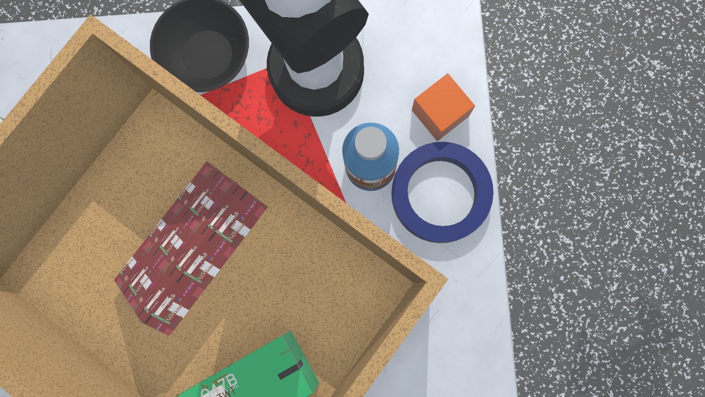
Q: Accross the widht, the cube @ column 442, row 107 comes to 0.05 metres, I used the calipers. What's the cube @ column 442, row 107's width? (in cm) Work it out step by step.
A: True span ≈ 5.0 cm (given)
Answer: 5.0 cm
